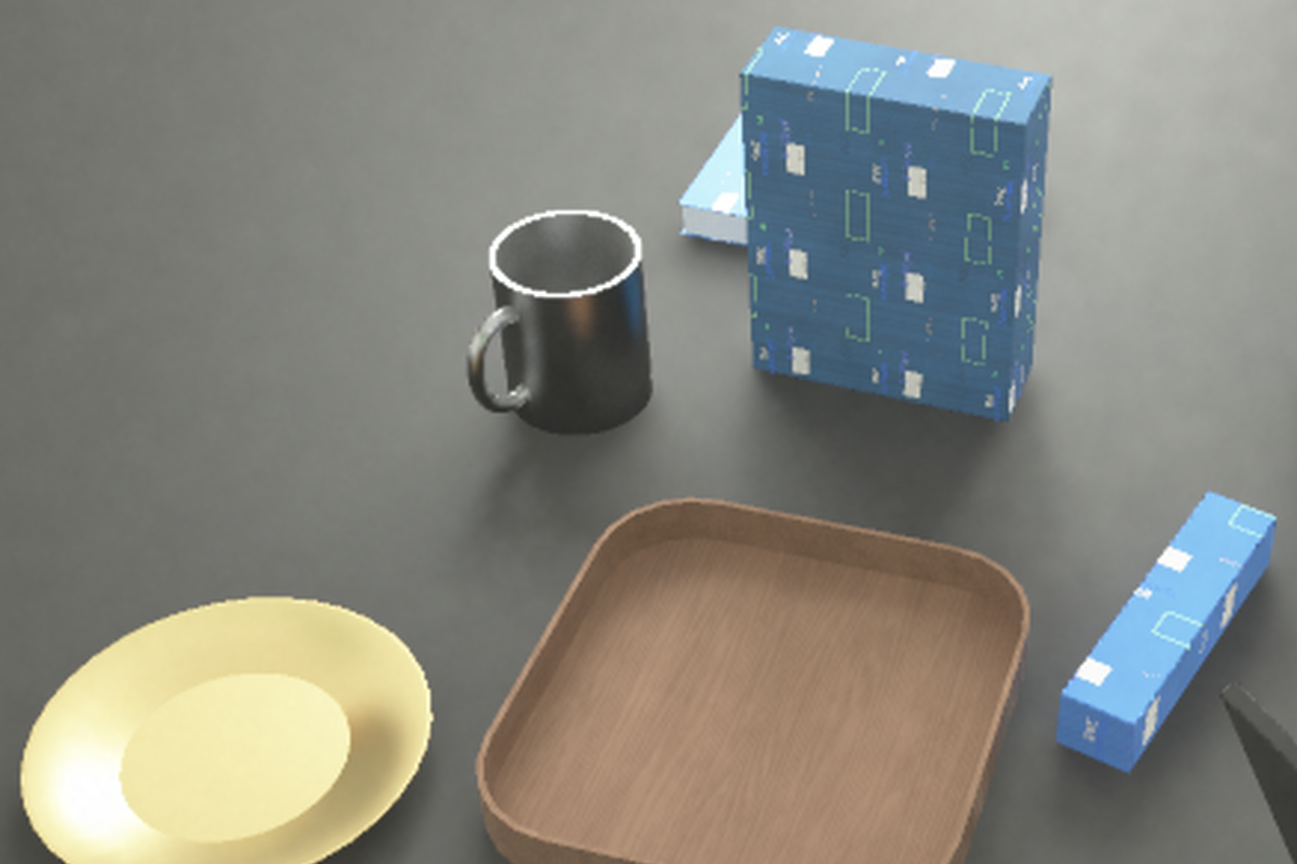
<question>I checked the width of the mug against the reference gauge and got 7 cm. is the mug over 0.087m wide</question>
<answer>no</answer>
